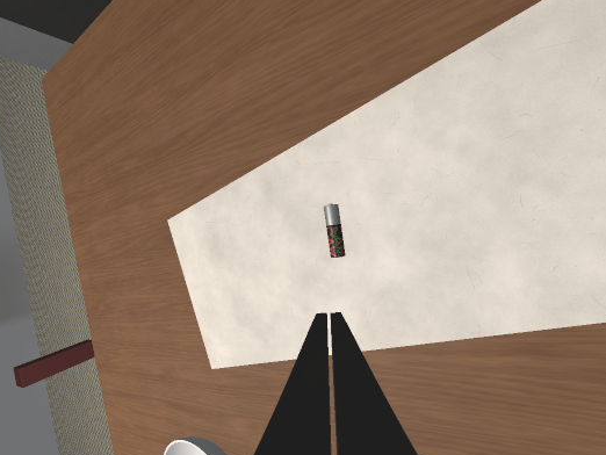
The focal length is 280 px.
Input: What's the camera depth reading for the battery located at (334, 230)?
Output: Approximately 262 mm.
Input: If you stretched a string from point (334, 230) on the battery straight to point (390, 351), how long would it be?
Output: About 124 mm.
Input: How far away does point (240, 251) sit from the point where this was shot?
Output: The depth is 350 mm.
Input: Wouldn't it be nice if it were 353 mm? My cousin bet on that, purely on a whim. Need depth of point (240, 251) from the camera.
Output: Looks like 350 mm.
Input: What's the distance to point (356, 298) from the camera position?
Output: Point (356, 298) sits about 272 mm away.
